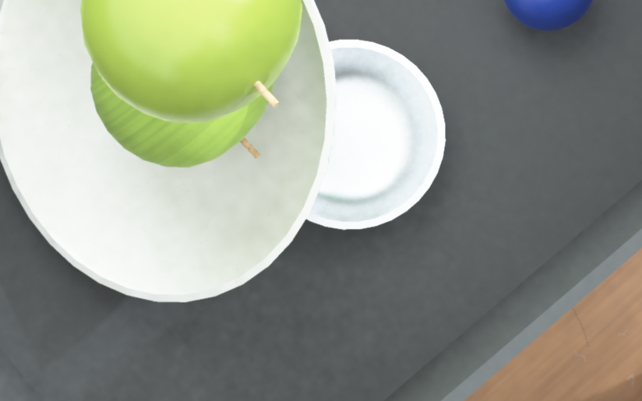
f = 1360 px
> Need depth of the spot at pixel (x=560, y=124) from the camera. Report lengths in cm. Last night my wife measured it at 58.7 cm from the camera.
58.7
